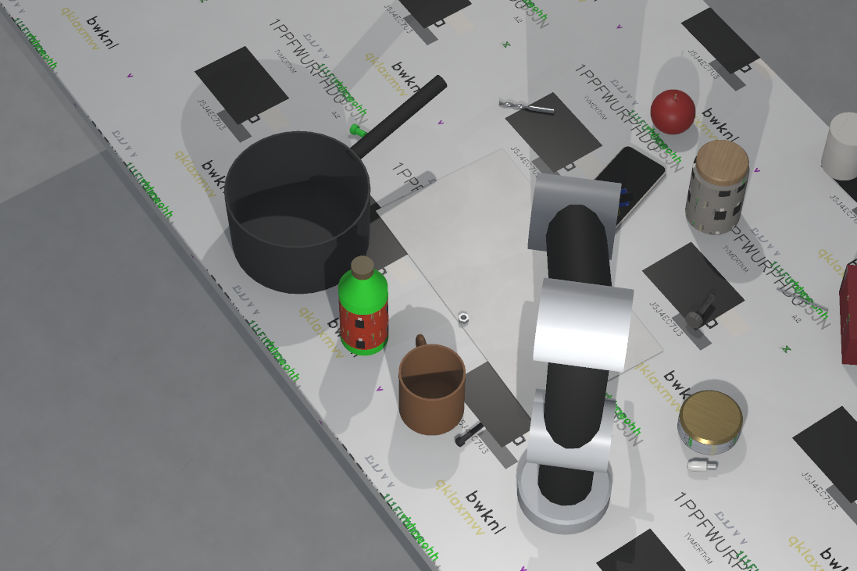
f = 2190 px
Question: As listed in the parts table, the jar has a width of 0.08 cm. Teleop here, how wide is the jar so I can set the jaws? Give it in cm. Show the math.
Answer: 0.08 cm can't be right, so I'll go by the picture.
Distance from the camera ≈ 304.4 cm
Opposite edges: (690, 181), (744, 192)
Size in the image = sqrt((744 - 690)^2 + (192 - 181)^2) = 55 px
True size = distance from the camera * size in the image / focal length = 304.4 * 55 / 2190 = 7.6 cm
